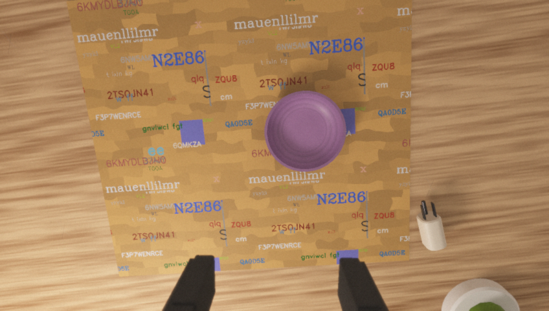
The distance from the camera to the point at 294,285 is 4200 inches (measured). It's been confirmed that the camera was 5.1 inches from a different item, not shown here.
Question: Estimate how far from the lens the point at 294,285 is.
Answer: Roughly 17.2 inches. The 4200 inches figure must have the wrong number or unit.

